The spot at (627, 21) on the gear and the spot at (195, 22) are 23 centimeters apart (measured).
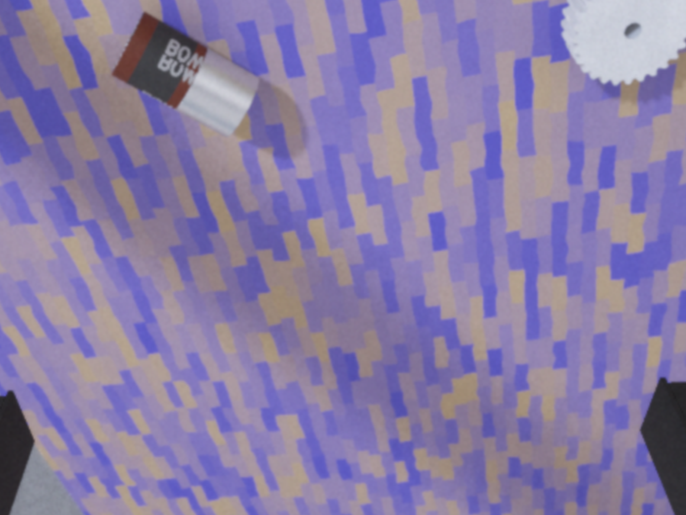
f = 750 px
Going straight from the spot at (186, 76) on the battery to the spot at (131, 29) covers 5.2 centimeters.
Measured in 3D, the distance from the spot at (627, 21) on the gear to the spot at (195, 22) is 23 centimeters.
